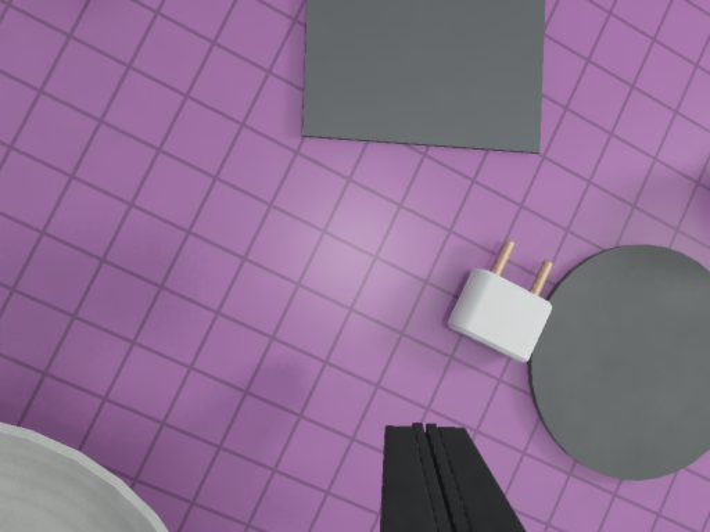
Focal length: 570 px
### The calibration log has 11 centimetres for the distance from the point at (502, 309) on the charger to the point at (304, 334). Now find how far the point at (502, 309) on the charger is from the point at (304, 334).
11 centimetres.

